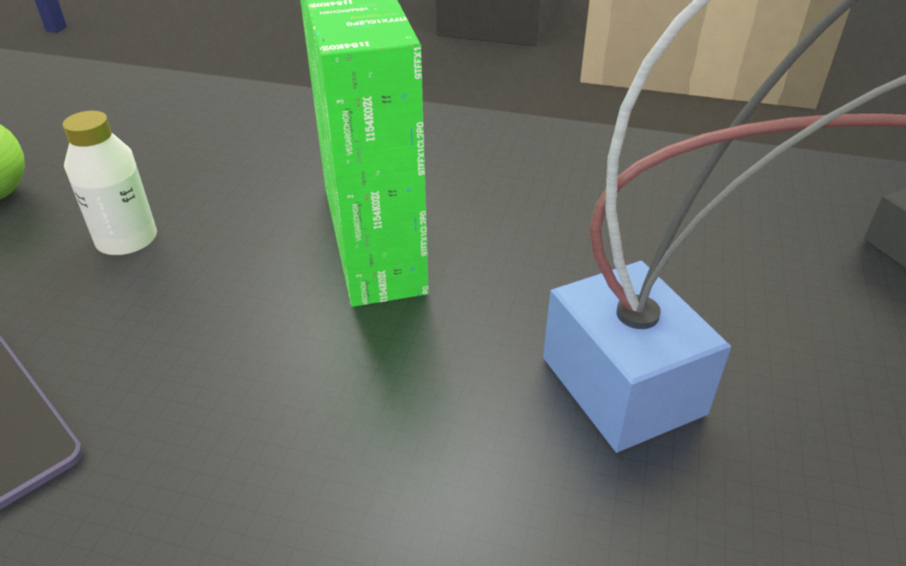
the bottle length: 11.2 cm
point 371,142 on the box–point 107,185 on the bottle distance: 22.6 cm
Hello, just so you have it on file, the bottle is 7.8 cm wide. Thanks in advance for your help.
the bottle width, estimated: 7.8 cm
